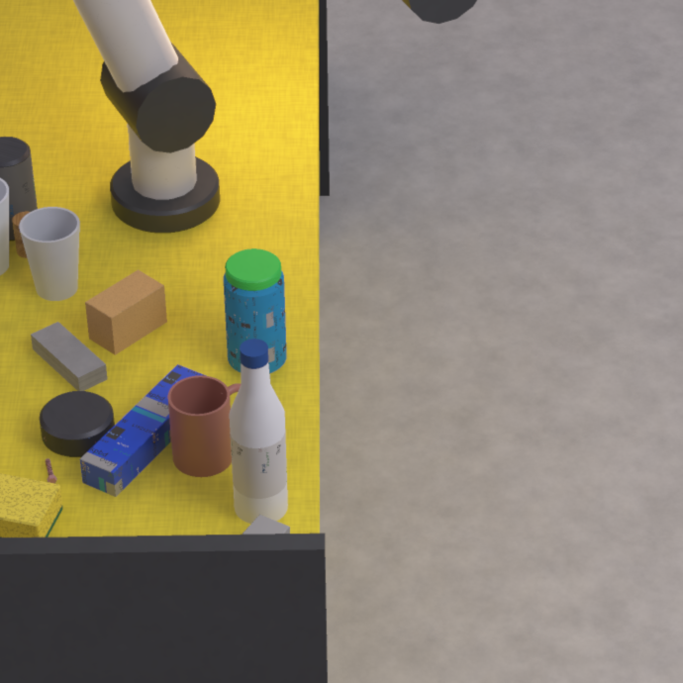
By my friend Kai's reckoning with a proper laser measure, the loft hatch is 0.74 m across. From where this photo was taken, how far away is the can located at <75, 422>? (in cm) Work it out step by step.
Physical size ≈ 8.7 cm
Endpoints: (47, 447), (99, 395)
Size in the image = sqrt((99 - 47)^2 + (447 - 395)^2) = 74 px
Focal length ≈ 2230 px
Distance from the camera = focal length * physical size / size in the image = 2230 * 8.7 / 74 = 262.2 cm
